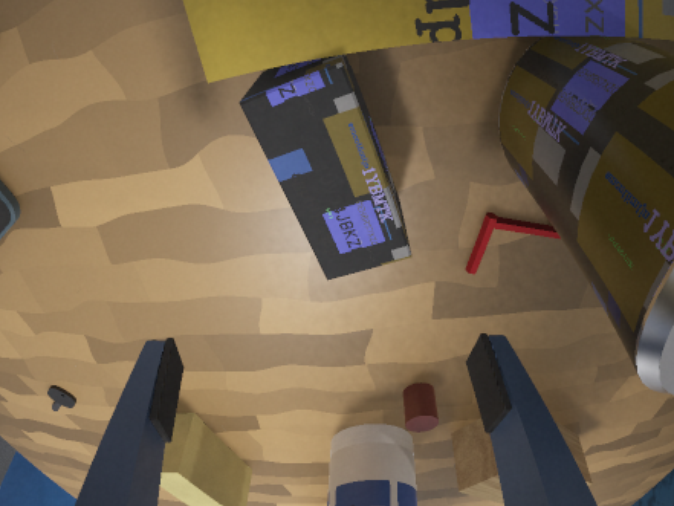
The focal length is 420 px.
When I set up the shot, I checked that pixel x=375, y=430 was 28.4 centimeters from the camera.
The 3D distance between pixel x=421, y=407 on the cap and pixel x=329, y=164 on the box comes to 17.6 centimeters.
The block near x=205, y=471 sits 27.8 centimeters from the camera.
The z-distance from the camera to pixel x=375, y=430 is 28.4 centimeters.
